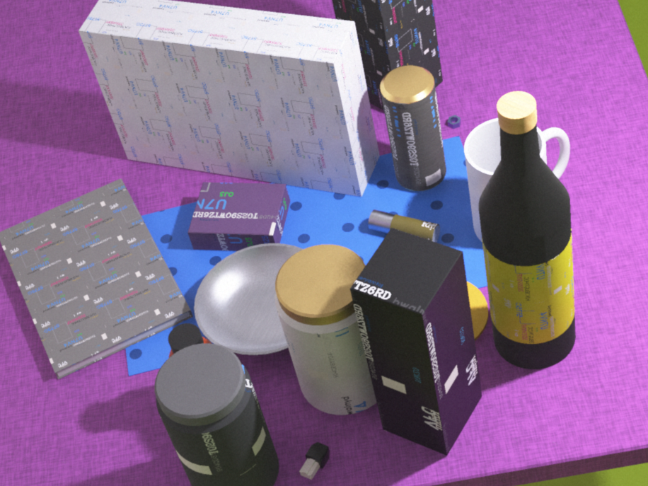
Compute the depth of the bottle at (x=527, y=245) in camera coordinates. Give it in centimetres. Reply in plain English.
The distance between the lens and the bottle at (x=527, y=245) is 114.7 cm.

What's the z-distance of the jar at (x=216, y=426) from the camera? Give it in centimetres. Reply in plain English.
The range from the camera to the jar at (x=216, y=426) is 113.3 cm.

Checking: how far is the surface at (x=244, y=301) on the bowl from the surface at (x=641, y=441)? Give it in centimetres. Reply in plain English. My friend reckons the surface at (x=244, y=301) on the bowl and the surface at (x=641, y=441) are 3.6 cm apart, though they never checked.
The distance from the surface at (x=244, y=301) on the bowl to the surface at (x=641, y=441) is 41 cm.

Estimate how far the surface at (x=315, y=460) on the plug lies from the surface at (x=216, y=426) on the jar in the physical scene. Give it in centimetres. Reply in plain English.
The direct distance between the surface at (x=216, y=426) on the jar and the surface at (x=315, y=460) on the plug works out to 14 cm.

